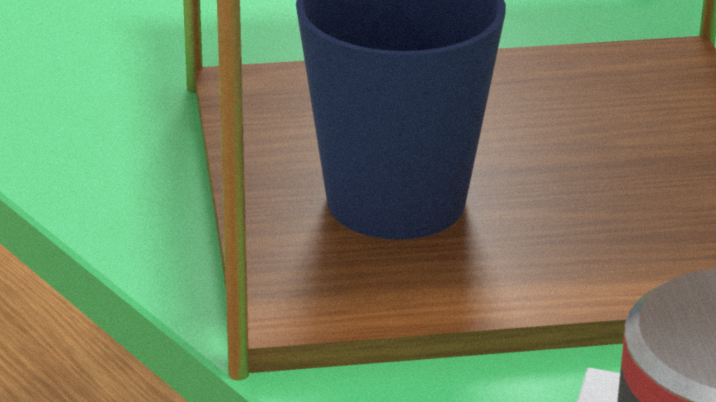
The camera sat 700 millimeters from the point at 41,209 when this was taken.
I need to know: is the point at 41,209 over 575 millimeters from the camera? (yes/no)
Yes
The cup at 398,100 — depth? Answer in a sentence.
That's 631 millimeters.
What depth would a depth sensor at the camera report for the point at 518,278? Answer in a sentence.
It's 651 millimeters away.
